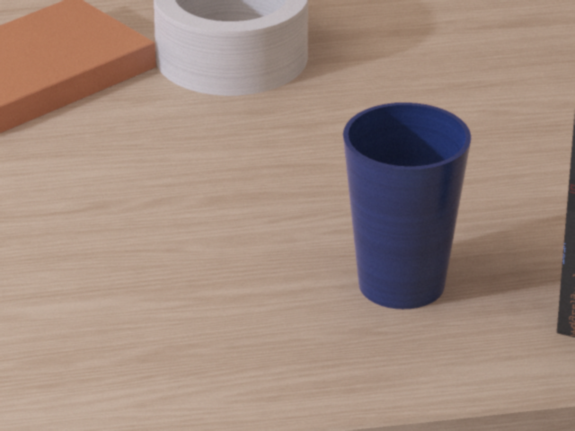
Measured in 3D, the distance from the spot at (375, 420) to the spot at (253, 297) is 13 cm.
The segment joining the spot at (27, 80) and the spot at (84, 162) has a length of 8 cm.
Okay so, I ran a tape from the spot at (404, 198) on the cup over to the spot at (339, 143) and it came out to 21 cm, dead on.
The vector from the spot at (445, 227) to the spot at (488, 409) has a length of 11 cm.
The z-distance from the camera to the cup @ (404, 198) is 131 cm.
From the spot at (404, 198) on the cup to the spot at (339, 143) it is 21 cm.
